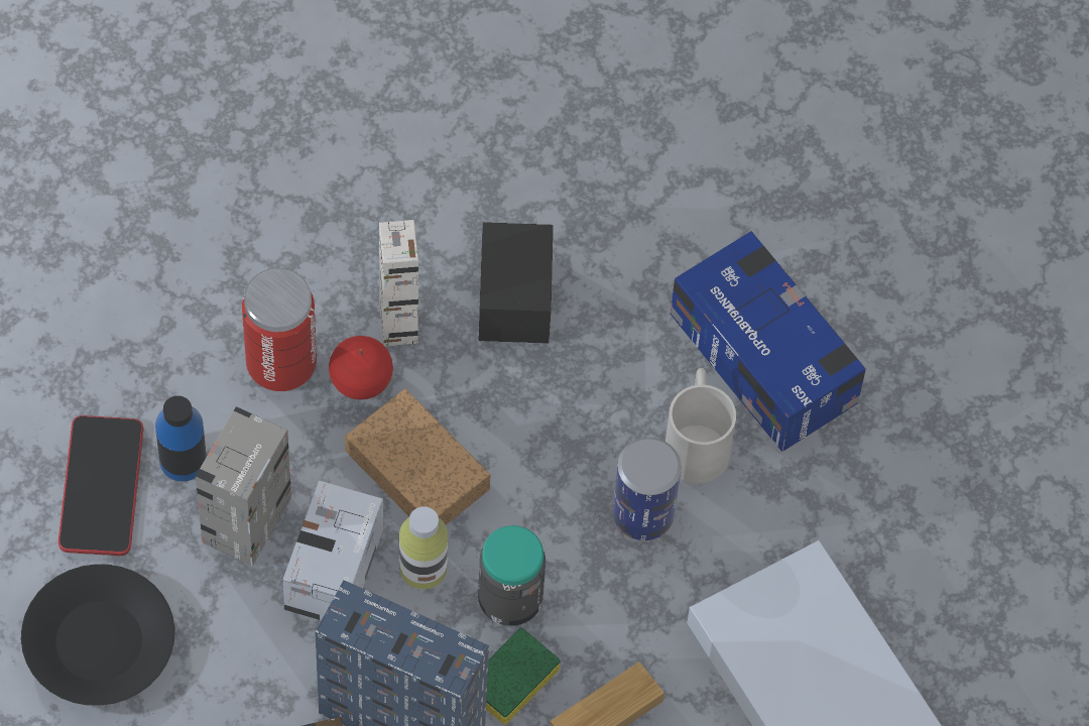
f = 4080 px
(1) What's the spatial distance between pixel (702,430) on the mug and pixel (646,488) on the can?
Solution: About 0.19 meters.
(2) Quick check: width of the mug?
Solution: About 0.07 meters.
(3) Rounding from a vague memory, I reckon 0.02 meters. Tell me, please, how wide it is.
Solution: About 0.07 meters.
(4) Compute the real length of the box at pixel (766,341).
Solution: About 0.22 meters.
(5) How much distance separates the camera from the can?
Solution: About 4.21 meters.
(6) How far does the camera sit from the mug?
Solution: About 4.37 meters.
